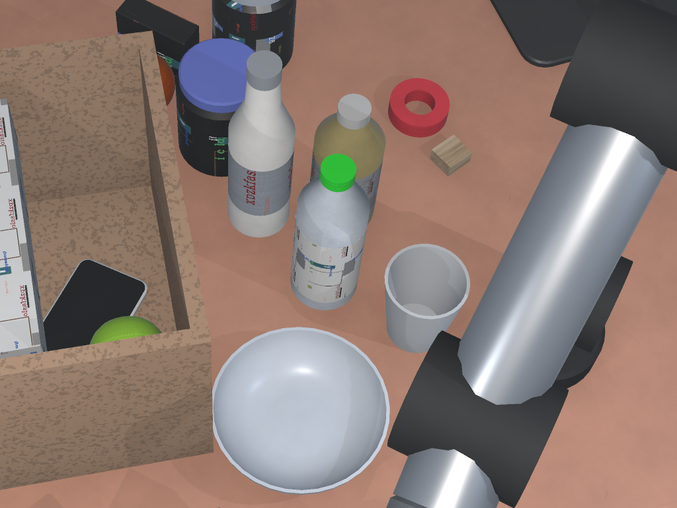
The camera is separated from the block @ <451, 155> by 133 centimeters.
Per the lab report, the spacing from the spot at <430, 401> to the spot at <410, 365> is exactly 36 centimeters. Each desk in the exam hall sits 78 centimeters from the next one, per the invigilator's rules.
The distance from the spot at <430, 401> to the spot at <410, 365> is 36 centimeters.
